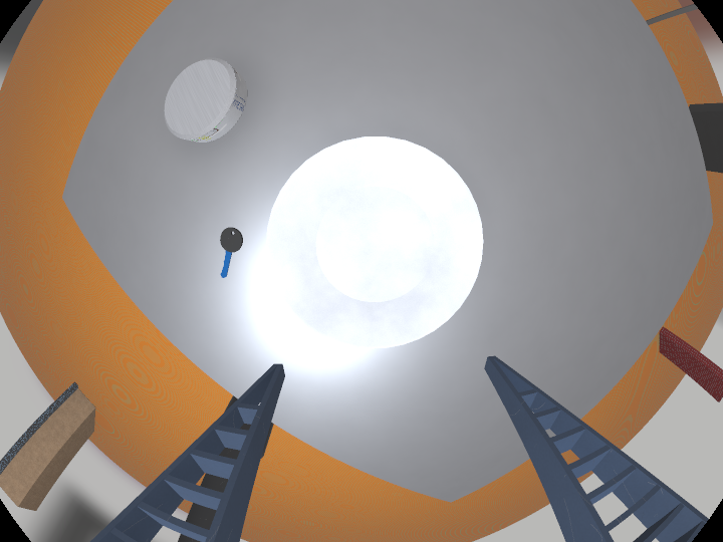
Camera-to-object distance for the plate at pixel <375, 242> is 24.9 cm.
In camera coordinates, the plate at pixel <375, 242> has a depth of 24.9 cm.
